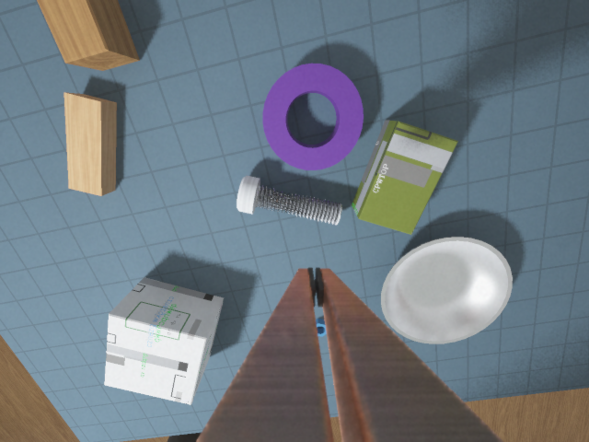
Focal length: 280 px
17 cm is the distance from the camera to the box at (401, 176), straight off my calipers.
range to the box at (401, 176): 17 cm
